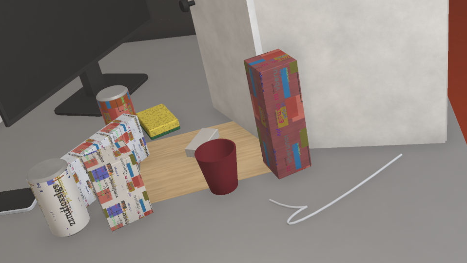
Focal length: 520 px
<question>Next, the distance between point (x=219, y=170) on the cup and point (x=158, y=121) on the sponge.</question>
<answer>~31.6 cm.</answer>
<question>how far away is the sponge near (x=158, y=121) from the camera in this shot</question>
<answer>~113.8 cm.</answer>
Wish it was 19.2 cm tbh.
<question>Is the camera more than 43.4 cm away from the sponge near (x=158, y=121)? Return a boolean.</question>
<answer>True</answer>
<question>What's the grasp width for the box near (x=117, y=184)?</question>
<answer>~7.6 cm.</answer>
